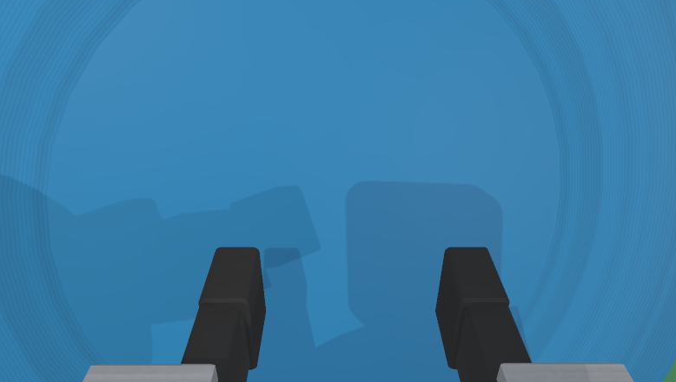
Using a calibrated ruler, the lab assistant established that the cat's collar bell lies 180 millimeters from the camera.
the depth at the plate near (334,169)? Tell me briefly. It's roughly 129 millimeters from the lens.
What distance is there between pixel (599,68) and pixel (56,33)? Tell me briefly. That's roughly 142 millimeters.
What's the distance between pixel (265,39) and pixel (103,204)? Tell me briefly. It's about 56 millimeters.
